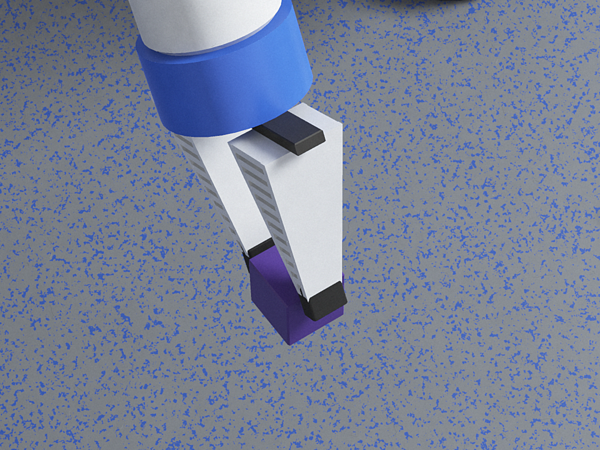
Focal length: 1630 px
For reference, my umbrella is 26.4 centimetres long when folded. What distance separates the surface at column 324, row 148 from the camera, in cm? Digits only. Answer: 68.2
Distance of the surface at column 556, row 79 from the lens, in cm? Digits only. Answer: 103.5
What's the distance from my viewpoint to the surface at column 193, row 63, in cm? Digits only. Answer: 66.9
